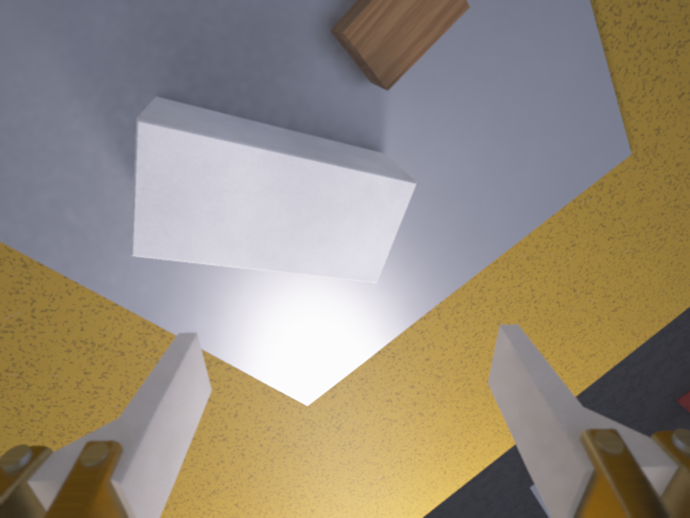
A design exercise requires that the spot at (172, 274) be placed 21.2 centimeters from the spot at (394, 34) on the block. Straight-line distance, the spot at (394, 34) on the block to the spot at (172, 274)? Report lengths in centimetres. It comes to 17.2 centimeters.
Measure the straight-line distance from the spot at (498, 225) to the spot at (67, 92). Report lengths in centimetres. 25.4 centimeters
